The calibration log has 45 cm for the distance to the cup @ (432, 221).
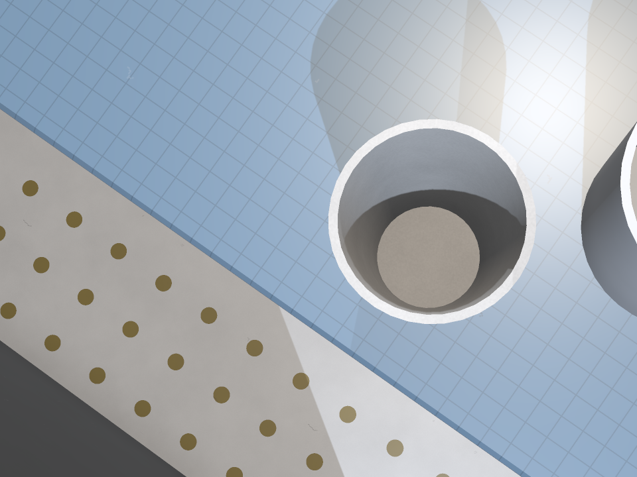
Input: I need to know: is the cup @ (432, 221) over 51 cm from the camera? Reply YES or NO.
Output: NO.
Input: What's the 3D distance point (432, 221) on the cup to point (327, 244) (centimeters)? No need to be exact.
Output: 4
